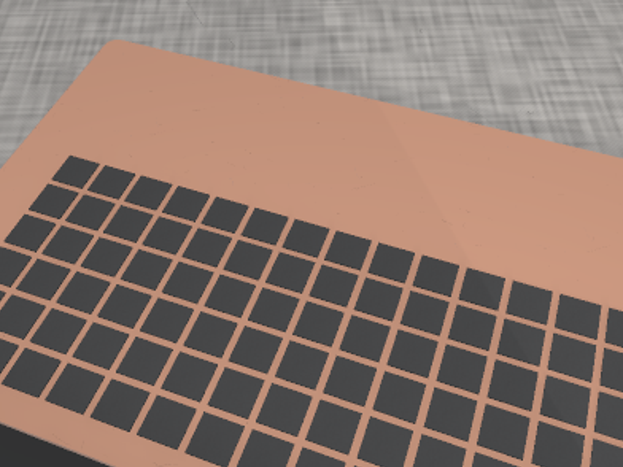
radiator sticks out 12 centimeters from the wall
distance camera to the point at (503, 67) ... 41 centimeters
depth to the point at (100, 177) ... 35 centimeters
